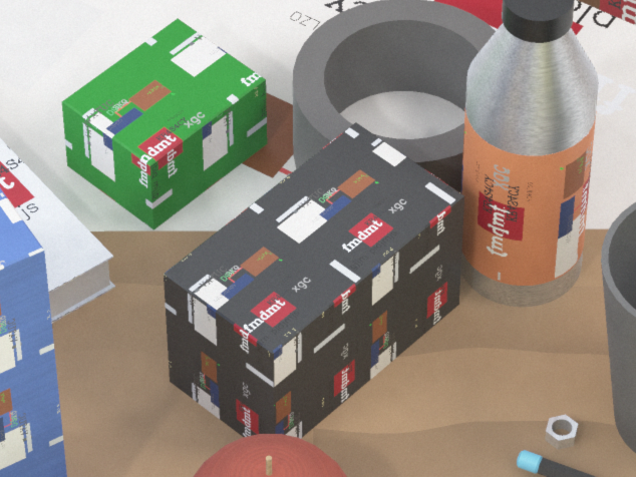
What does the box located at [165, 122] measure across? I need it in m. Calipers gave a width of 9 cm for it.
0.09 m
